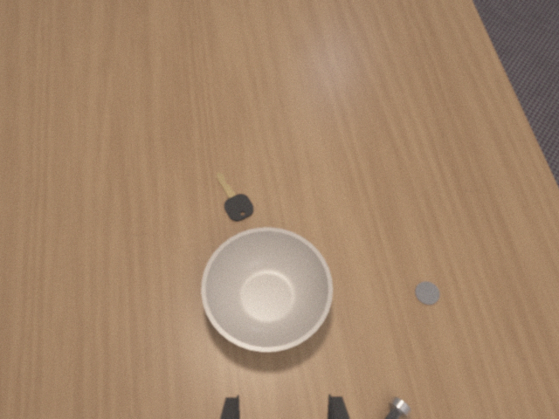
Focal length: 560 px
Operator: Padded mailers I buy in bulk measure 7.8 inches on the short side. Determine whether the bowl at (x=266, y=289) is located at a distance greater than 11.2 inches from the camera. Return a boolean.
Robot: true
